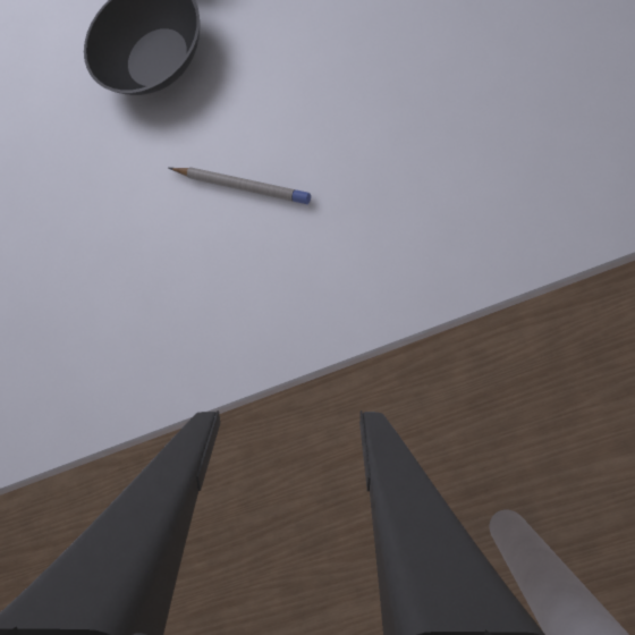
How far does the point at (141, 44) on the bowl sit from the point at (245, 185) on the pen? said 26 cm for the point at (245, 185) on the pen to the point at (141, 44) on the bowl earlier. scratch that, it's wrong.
about 21.4 cm
